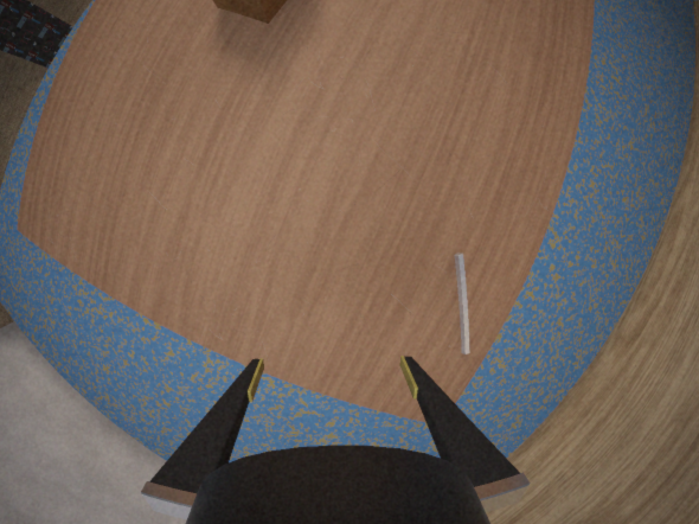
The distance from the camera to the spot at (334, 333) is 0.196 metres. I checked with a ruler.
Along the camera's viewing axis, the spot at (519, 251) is 0.194 metres out.
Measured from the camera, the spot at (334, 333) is 0.196 metres away.
